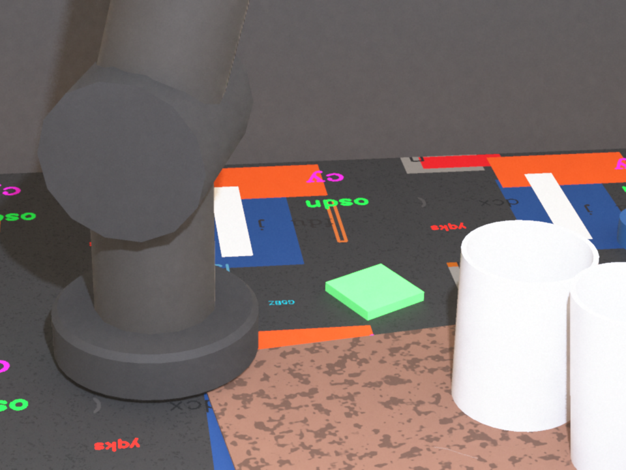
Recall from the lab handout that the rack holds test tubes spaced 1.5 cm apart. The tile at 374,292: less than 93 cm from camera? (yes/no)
no
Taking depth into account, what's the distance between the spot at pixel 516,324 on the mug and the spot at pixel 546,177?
38.3 cm
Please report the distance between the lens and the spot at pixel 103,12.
136.8 cm
